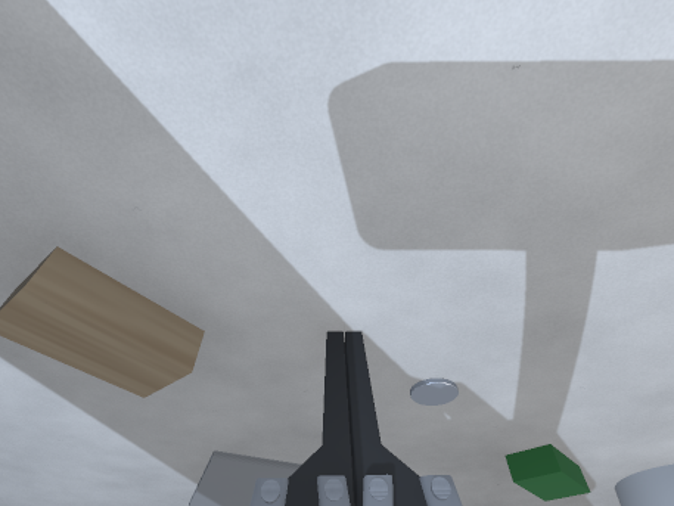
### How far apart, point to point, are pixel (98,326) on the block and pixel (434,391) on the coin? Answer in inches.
4.7 inches

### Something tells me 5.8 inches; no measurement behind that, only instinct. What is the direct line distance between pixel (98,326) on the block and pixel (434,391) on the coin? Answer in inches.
4.7 inches

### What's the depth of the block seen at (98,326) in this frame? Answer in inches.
4.1 inches

